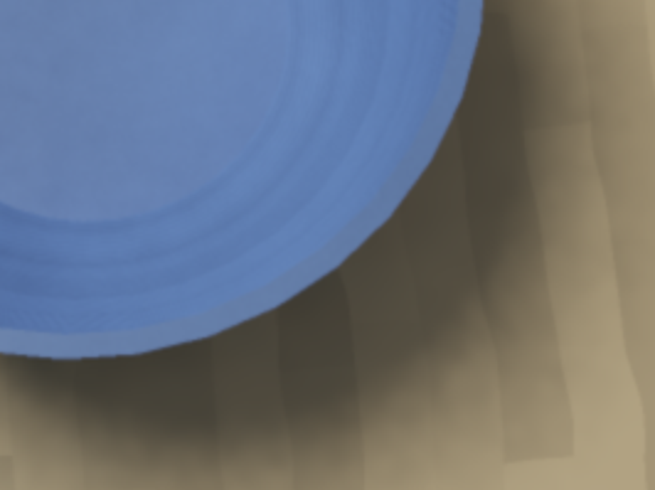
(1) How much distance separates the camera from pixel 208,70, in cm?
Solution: 38.2 centimeters.
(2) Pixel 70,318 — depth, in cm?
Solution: 35.6 centimeters.
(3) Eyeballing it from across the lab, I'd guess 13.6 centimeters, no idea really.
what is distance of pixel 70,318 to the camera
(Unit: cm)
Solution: 35.6 centimeters.
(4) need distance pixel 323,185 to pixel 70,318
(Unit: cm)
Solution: 3.8 centimeters.
